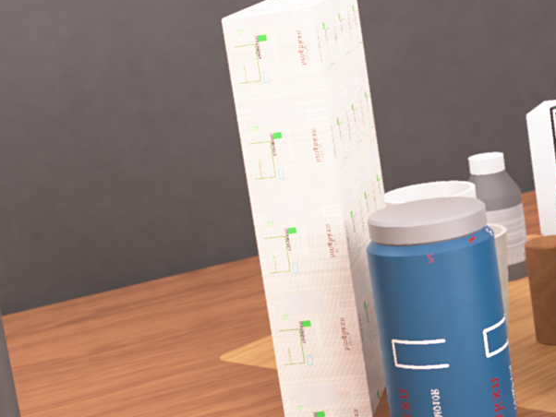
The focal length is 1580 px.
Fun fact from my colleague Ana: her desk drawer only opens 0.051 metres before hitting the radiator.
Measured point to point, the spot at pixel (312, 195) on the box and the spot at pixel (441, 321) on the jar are 0.13 metres apart.
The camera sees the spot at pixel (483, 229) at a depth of 1 metre.
